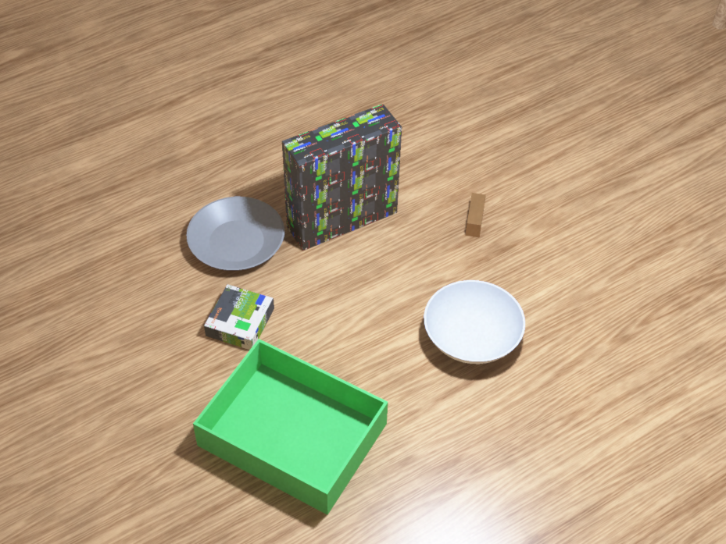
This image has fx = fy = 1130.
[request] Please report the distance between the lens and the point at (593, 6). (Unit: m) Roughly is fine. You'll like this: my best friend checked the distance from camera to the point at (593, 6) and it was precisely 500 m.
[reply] That 500 m doesn't fit this picture. I'd estimate 2.2 m.
